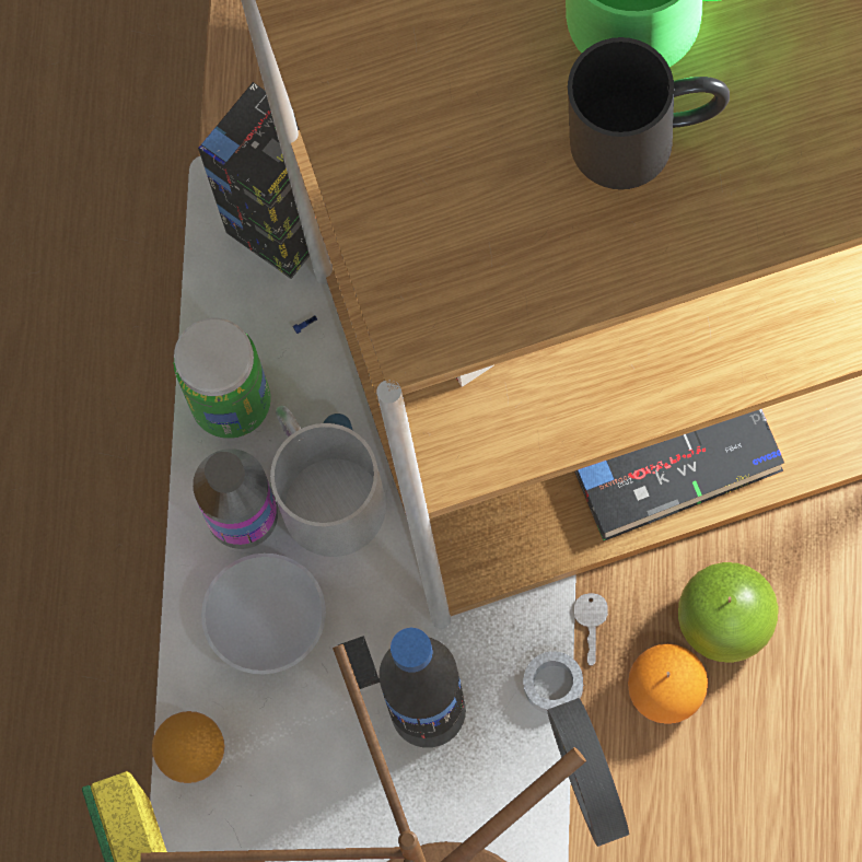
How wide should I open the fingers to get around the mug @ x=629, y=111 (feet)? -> 0.3 ft
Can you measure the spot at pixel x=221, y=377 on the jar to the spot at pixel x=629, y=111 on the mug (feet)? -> 2 ft
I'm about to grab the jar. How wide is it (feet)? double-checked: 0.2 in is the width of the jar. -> I think there's been a mix-up: it looks like 0.2 ft, not 0.2 in.
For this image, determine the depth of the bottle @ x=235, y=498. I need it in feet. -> 8.8 ft
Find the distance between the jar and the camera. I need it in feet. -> 8.8 ft
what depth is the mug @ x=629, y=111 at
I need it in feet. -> 7.3 ft
